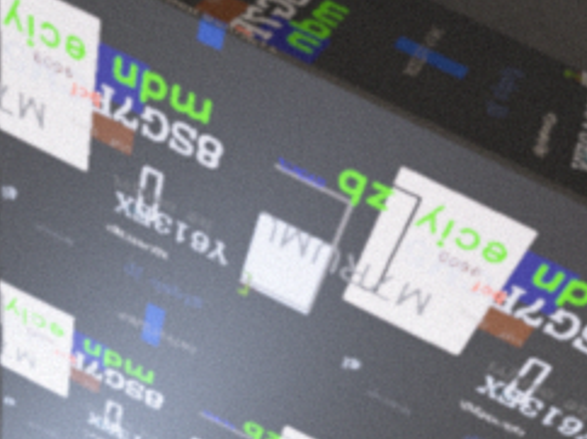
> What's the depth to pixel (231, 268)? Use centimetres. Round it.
roughly 14 centimetres
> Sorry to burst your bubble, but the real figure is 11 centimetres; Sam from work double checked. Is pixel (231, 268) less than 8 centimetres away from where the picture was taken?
no
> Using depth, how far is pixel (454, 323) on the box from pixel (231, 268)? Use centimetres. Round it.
roughly 3 centimetres
